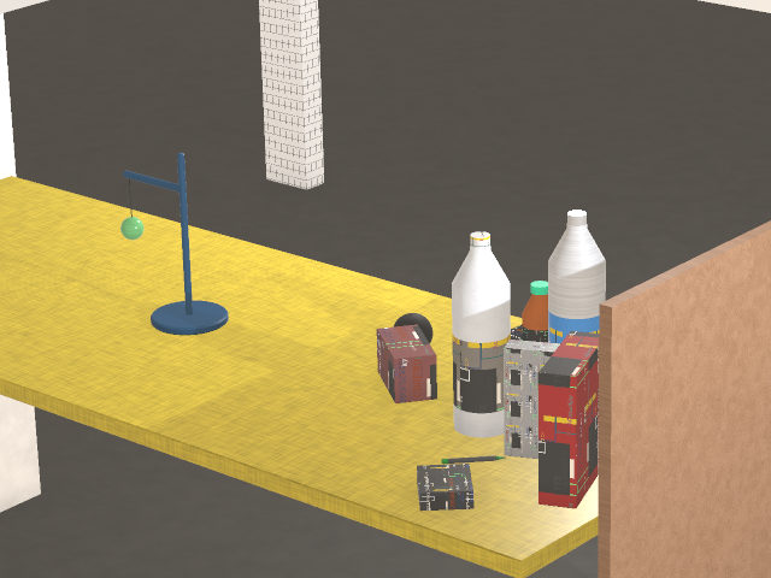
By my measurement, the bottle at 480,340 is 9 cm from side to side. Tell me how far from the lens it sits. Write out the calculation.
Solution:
Actual size = 9.0 cm (as stated)
Endpoints: (452, 334), (510, 334)
Size in the image = 510 − 452 = 58 px
Focal length ≈ 2650 px
Depth = focal length × actual size ÷ size in the image = 2650 × 9.0 ÷ 58 = 411.2 cm
